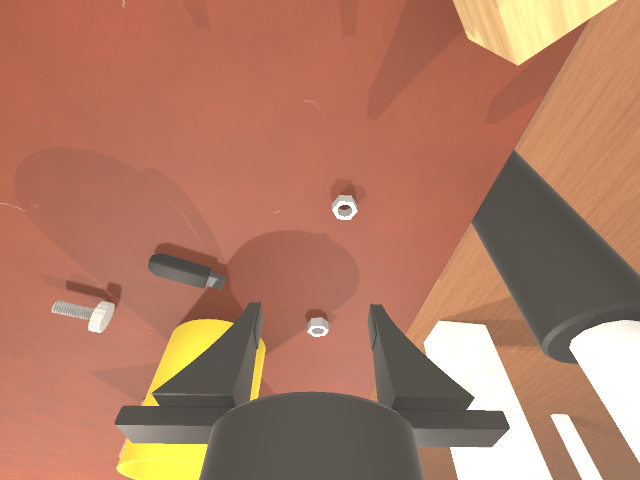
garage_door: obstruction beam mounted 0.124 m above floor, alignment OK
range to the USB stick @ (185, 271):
0.213 m
